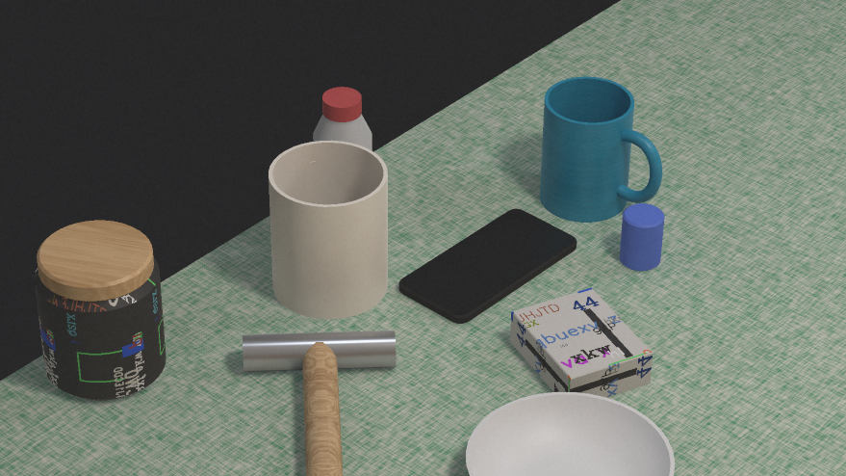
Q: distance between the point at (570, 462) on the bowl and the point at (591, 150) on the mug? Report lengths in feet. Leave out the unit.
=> 1
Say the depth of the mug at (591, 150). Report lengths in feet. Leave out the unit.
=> 5.9
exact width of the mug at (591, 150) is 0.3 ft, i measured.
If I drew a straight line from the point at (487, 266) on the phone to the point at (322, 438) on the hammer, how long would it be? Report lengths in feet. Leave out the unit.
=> 0.8
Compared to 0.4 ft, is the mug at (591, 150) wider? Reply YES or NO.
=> NO
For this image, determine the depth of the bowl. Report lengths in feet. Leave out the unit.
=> 5.3
